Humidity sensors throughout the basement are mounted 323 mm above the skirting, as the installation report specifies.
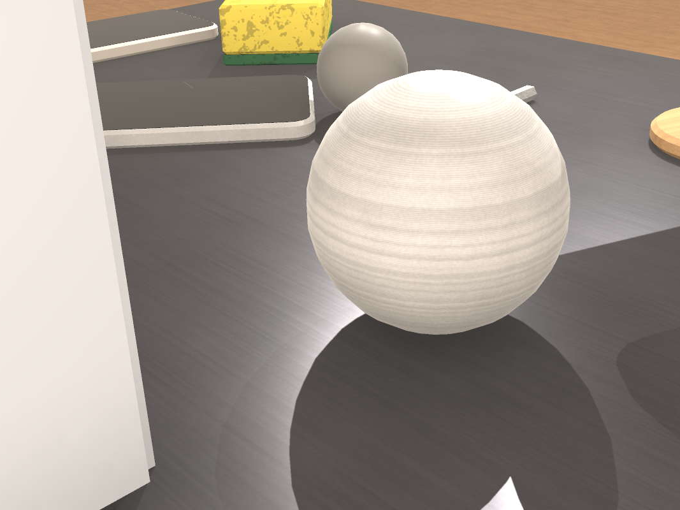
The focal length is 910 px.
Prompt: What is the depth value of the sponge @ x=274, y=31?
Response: Approximately 494 mm.

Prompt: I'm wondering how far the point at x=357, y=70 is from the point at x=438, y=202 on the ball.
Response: 198 mm or so.

